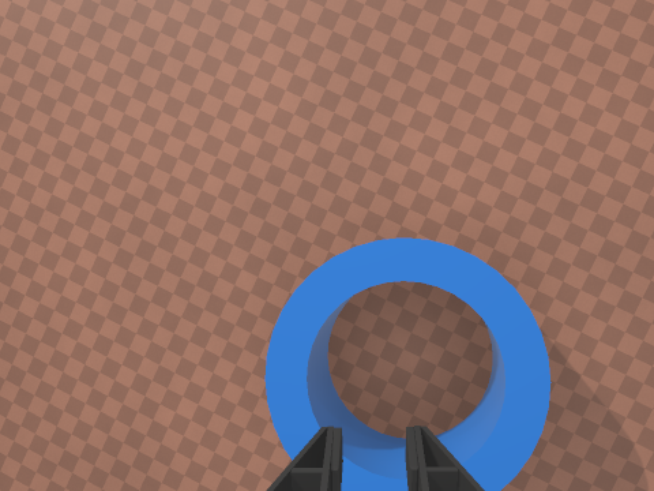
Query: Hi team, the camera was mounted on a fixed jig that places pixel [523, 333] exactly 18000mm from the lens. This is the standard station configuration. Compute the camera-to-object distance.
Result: I think there's been a mix-up: it looks like 223mm, not 18000mm.
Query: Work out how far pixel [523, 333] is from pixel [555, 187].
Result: 79mm
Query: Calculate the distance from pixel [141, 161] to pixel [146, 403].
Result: 116mm
